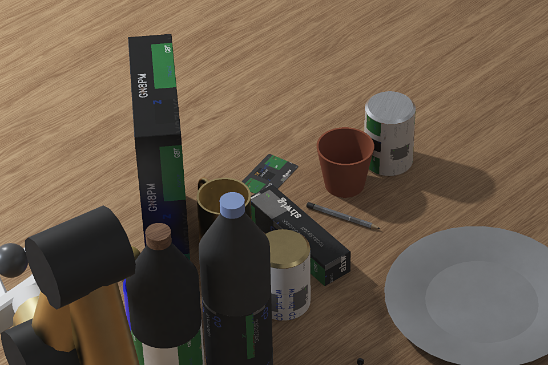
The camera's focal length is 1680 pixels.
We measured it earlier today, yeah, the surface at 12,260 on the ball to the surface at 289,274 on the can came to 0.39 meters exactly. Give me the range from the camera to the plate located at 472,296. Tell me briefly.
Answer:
Depth: 2.33 meters.
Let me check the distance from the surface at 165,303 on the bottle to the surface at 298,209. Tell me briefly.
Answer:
Straight line: 0.45 meters.
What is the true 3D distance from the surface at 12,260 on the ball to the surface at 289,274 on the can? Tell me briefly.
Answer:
According to the information above, 0.39 meters.
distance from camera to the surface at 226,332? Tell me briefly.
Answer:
The camera is 2.12 meters from the surface at 226,332.
